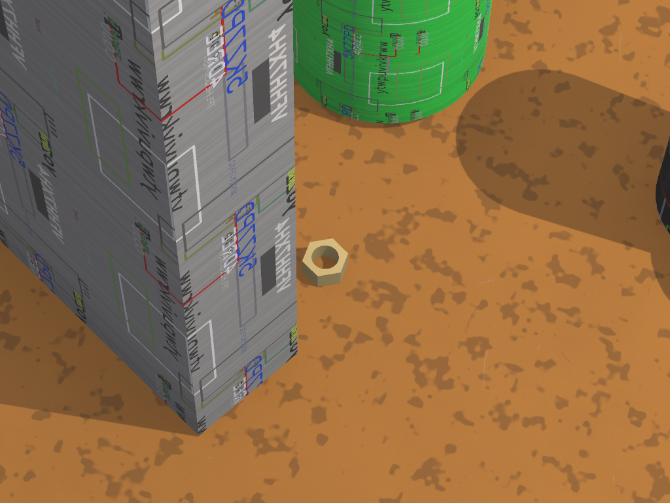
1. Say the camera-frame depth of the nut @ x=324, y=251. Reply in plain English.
The range from the camera to the nut @ x=324, y=251 is 759 mm.
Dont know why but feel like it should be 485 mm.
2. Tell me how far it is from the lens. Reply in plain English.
The range from the camera to the nut @ x=324, y=251 is 759 mm.
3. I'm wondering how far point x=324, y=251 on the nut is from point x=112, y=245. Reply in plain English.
The vector from point x=324, y=251 on the nut to point x=112, y=245 has a length of 128 mm.
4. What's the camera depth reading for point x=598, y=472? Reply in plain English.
Point x=598, y=472 sits 715 mm from the camera.
